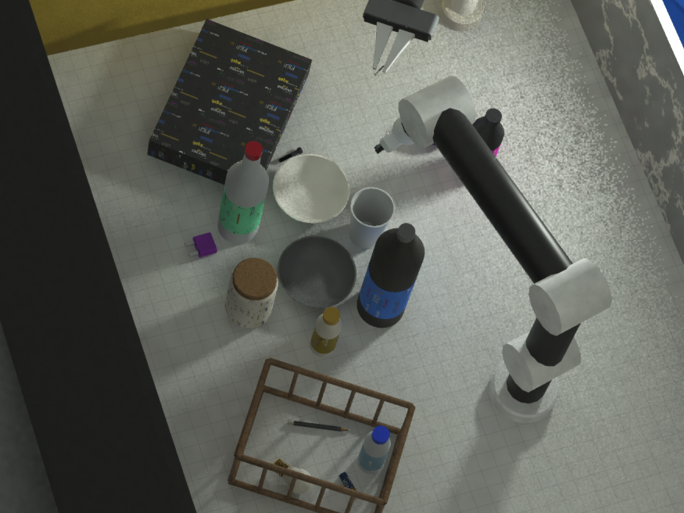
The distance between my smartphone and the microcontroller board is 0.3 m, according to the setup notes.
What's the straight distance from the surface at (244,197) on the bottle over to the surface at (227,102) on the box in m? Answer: It's about 0.3 m.
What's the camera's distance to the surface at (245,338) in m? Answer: About 4.4 m from the camera.
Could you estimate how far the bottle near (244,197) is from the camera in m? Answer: Estimated at 4.3 m.
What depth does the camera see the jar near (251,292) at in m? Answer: Approximately 4.3 m.
